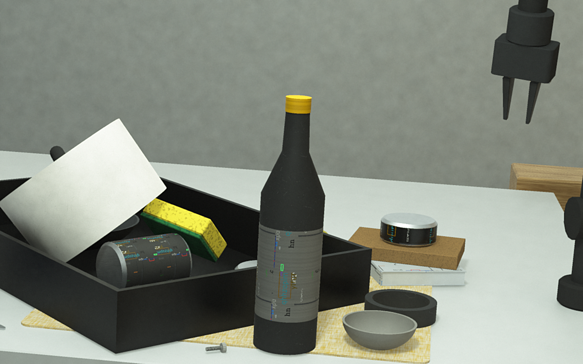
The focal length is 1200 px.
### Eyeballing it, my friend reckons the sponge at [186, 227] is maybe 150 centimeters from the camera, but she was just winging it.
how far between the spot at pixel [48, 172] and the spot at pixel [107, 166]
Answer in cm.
Roughly 8 centimetres in a straight line.

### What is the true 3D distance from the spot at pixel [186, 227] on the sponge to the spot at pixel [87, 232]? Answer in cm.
14 centimetres or so.

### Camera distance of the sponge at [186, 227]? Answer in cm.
About 162 centimetres.

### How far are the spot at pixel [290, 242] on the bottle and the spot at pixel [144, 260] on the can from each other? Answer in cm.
I get 27 centimetres.

